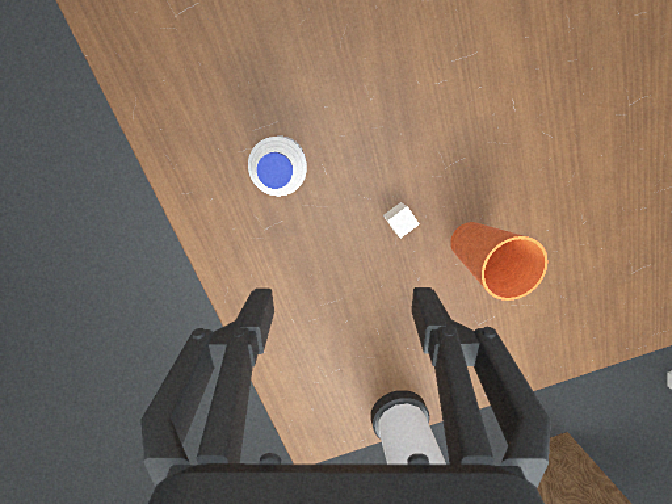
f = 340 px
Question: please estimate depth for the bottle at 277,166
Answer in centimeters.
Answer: 28.8 cm

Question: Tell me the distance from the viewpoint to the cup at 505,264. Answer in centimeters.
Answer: 41.7 cm

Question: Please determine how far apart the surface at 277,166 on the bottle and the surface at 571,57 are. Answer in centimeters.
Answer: 37.3 cm

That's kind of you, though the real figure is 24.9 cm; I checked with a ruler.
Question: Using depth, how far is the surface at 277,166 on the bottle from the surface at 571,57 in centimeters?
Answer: 24.9 cm

